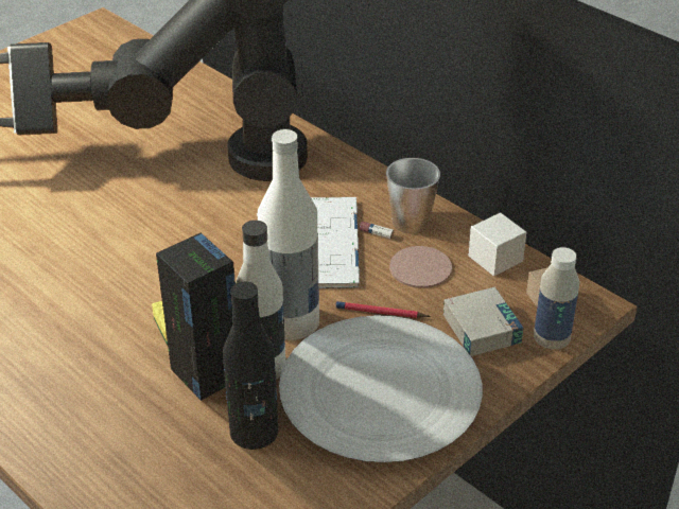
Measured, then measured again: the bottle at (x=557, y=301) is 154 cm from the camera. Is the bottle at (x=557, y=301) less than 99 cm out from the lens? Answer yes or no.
No

